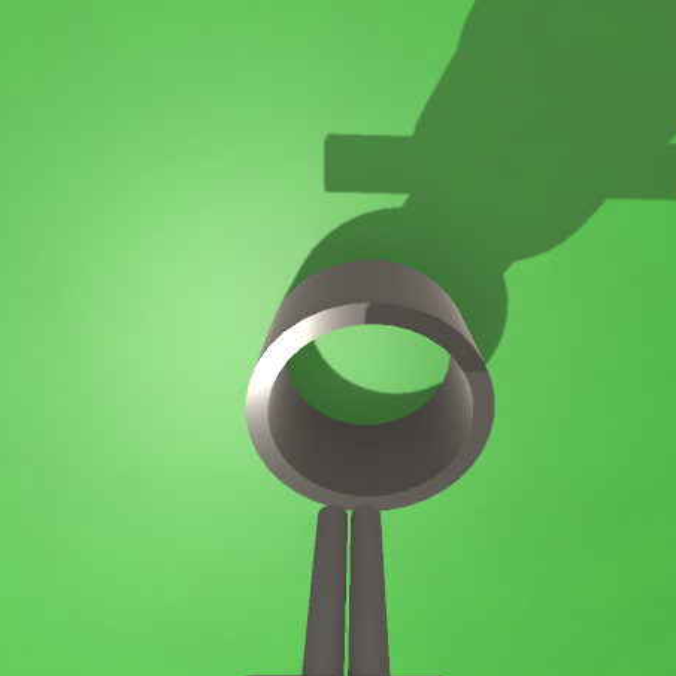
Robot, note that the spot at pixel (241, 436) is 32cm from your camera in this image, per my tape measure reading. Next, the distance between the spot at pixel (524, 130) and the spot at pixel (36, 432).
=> Approx. 33.3cm
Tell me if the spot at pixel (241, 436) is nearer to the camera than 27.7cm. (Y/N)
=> N
